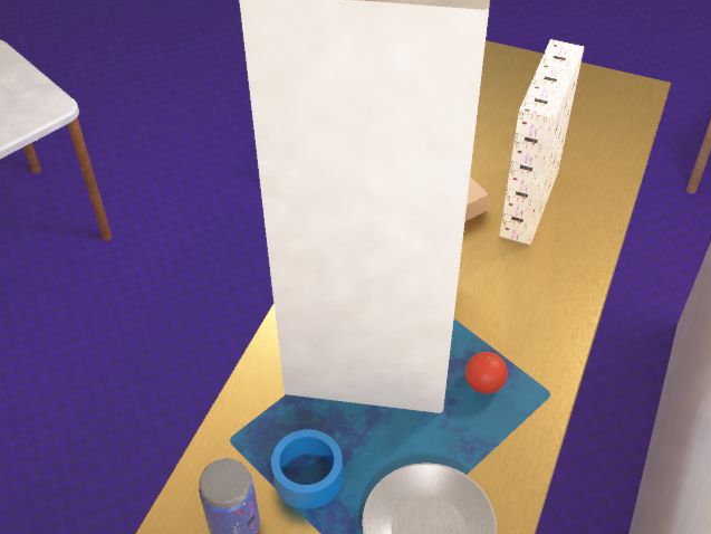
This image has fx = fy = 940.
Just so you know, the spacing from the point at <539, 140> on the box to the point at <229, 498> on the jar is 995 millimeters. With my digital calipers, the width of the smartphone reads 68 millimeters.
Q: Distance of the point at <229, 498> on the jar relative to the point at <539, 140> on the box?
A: 995 millimeters
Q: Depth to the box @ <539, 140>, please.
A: 2034 millimeters
